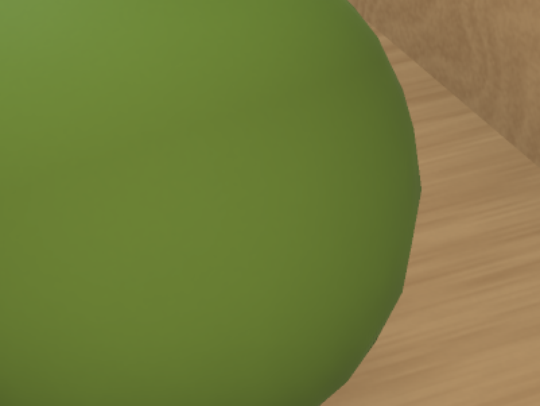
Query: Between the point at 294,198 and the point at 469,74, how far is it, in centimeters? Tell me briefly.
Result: Straight line: 10.4 cm.
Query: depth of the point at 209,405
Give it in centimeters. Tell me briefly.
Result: Somewhere near 18.4 cm.
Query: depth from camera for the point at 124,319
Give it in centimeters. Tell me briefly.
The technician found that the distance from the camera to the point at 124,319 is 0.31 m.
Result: 31 cm.
